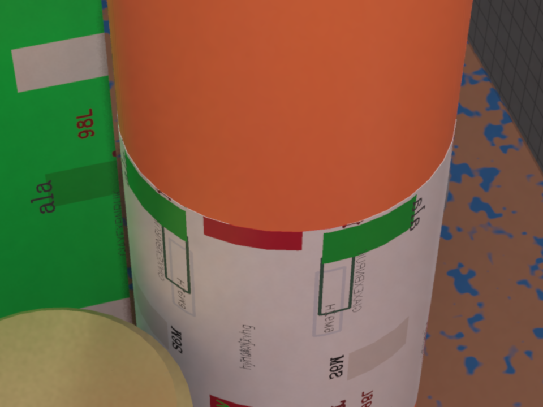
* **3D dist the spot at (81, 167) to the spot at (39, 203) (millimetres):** 19
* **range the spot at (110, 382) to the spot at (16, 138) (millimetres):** 97
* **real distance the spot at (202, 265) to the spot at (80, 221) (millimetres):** 113
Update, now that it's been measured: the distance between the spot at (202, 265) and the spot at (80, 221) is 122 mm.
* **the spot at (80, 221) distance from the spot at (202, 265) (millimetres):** 122
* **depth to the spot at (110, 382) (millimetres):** 415
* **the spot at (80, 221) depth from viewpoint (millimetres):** 519
